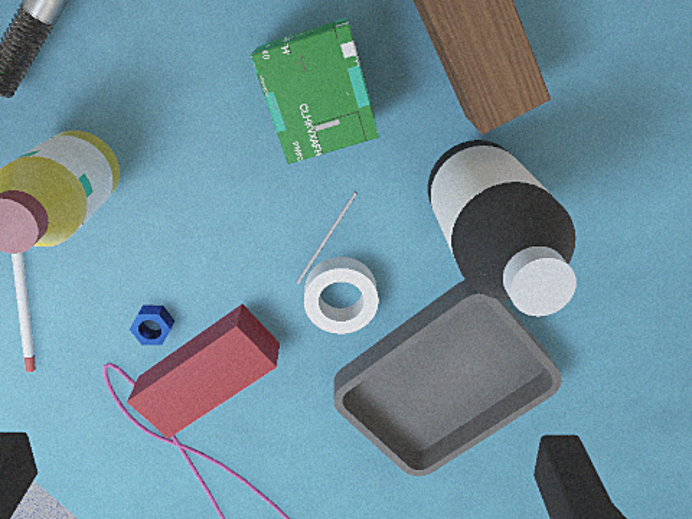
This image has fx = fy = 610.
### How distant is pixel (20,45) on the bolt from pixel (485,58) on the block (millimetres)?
260mm.

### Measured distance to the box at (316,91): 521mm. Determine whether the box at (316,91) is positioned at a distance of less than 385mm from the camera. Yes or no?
No.

